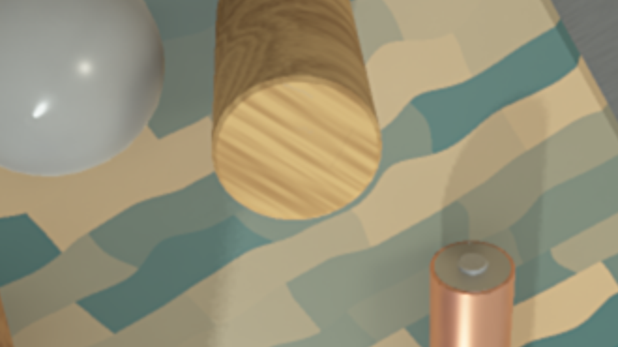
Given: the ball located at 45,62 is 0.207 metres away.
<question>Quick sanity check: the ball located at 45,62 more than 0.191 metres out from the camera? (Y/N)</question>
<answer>Y</answer>
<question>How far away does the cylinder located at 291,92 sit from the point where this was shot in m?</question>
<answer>about 0.194 metres</answer>
